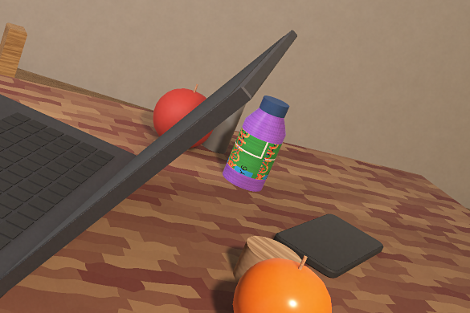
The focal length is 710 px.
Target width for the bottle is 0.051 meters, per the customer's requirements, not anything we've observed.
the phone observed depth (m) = 0.693
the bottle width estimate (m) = 0.047
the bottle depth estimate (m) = 0.764
